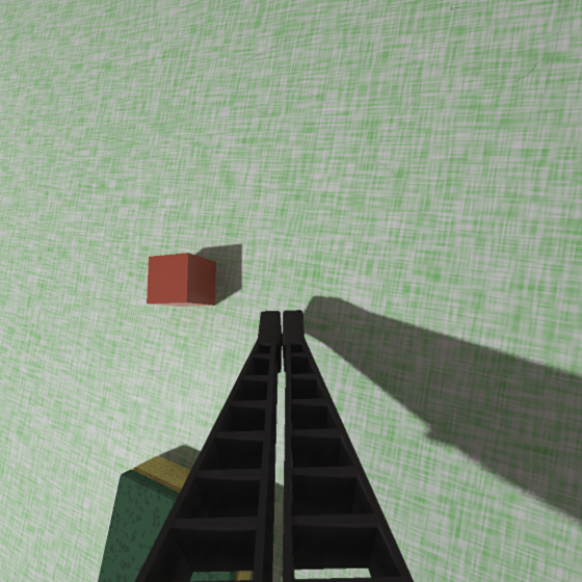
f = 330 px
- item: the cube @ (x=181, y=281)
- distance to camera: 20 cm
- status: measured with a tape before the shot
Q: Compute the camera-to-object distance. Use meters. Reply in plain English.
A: From what you told me, 0.2 meters.
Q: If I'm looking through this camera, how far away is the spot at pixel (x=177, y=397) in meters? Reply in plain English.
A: It's 0.229 meters away.
